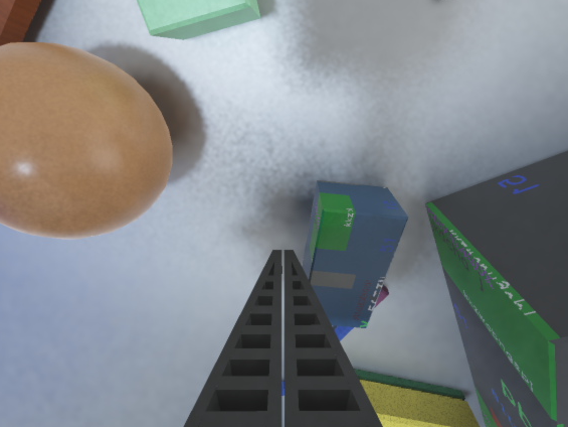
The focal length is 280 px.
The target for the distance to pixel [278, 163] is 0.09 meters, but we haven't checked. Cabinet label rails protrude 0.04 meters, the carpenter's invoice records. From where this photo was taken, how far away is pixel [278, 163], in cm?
11.7 cm
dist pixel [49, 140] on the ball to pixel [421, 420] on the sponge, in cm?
22.6 cm
